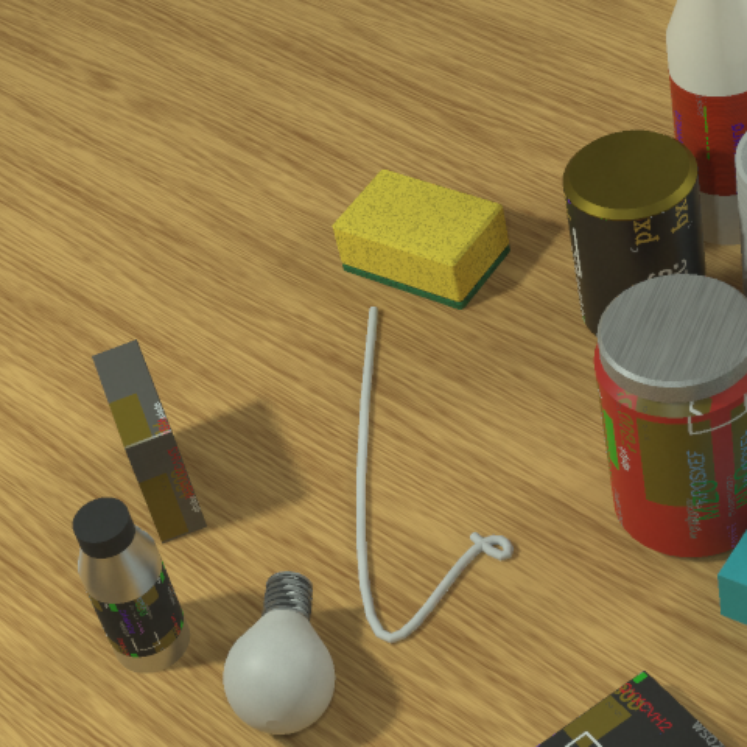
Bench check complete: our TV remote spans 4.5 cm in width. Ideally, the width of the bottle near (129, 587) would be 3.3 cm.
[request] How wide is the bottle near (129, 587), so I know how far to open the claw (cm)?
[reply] 4.3
